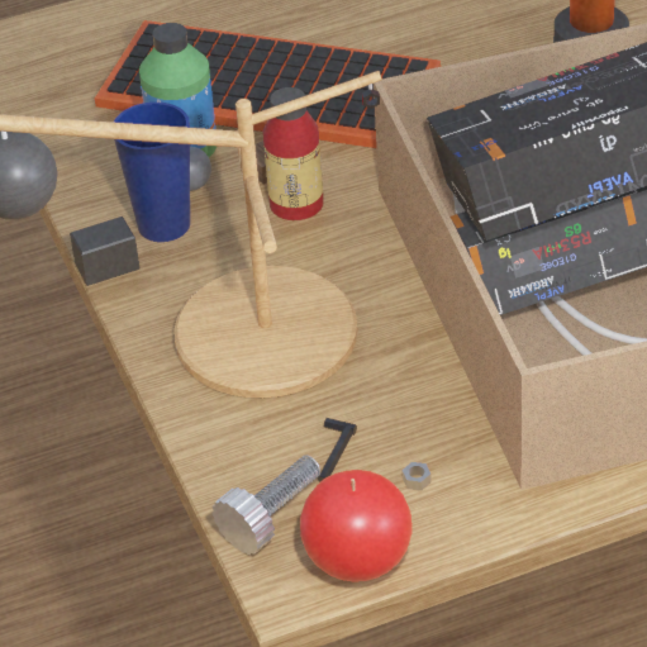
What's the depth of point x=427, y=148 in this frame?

1.9 m

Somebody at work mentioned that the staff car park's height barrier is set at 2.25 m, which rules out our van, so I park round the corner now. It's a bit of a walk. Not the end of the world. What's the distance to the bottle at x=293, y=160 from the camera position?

1.85 m

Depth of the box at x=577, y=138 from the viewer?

1.63 m

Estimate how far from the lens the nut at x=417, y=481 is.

1.65 m

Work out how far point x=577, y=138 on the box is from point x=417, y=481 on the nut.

0.29 m

